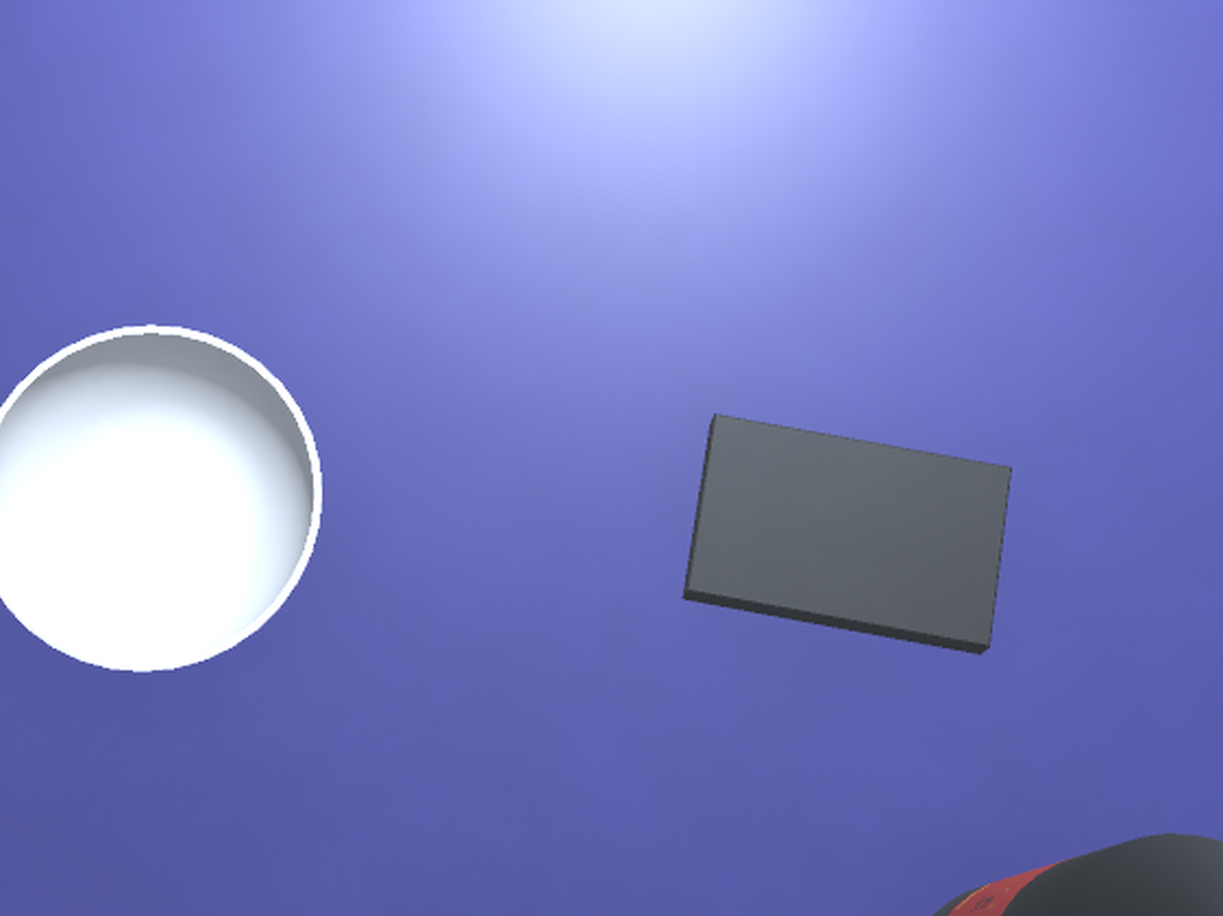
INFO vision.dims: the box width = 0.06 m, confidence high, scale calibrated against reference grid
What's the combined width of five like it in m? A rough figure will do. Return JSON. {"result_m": 0.3}
